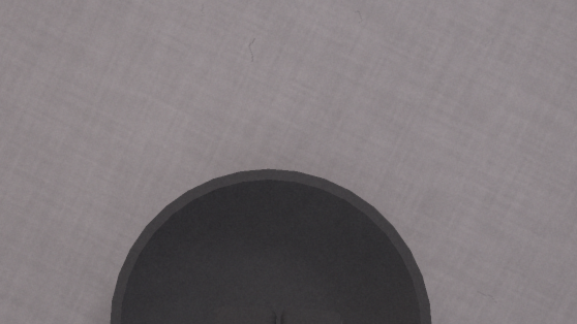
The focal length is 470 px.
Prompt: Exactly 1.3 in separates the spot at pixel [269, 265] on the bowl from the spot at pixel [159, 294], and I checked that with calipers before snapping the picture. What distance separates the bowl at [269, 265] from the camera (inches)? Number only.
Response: 5.6

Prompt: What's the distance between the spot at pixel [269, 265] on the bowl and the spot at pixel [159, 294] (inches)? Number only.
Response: 1.3

